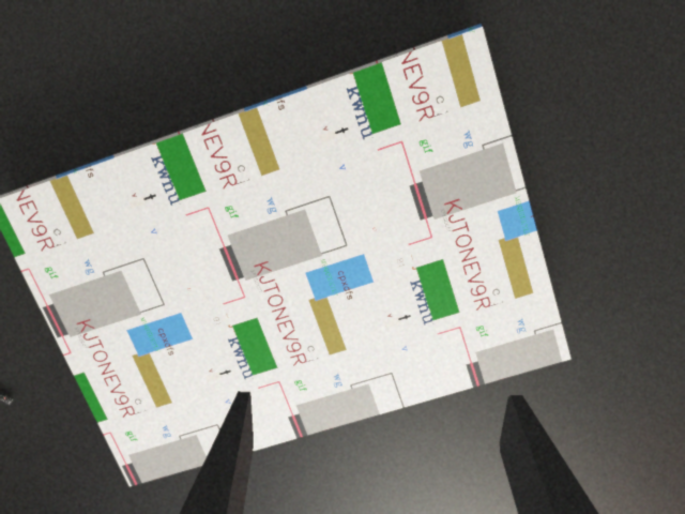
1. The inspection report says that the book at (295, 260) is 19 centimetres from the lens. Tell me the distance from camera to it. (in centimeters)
19 centimetres
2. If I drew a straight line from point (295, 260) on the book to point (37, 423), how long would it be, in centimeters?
11.8 centimetres
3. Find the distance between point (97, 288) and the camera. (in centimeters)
19.4 centimetres
